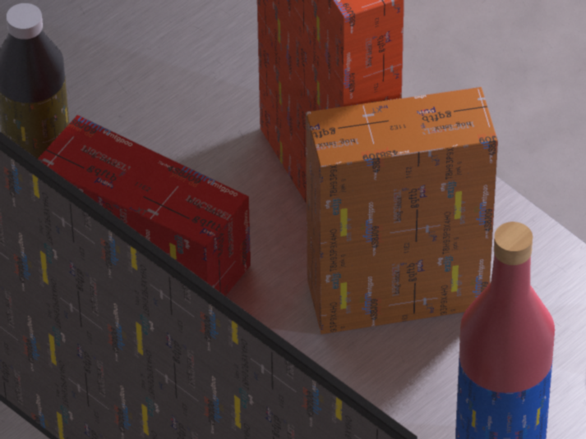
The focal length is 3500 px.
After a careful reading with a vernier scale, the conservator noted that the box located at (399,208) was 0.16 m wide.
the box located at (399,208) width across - 0.16 m.
